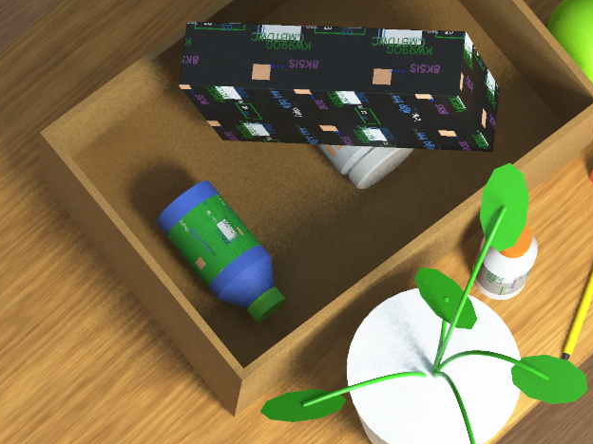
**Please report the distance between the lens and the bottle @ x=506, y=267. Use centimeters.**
371 centimetres.

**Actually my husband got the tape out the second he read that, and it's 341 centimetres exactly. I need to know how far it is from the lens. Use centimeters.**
341 centimetres.

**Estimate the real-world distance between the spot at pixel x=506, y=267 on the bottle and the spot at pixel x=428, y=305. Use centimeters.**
8 centimetres.

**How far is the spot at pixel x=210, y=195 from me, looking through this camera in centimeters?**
344 centimetres.

